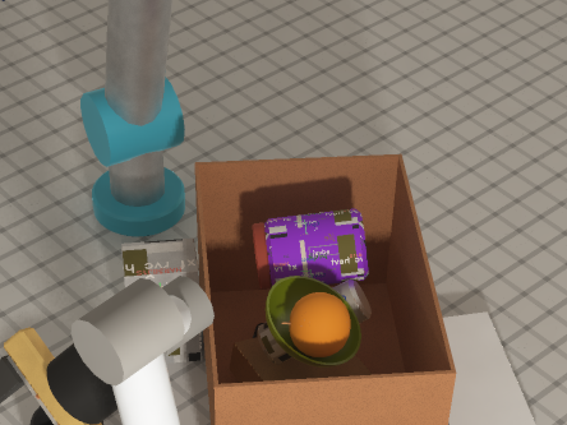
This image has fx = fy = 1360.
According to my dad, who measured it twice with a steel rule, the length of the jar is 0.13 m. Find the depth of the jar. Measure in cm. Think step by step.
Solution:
Physical size ≈ 13.0 cm (given)
Opposite edges: (255, 256), (364, 243)
Size in pixels = √((364 − 255)² + (256 − 243)²) = 110 px
Distance = focal length × physical size / size in pixels = 1360 × 13.0 / 110 = 160.7 cm
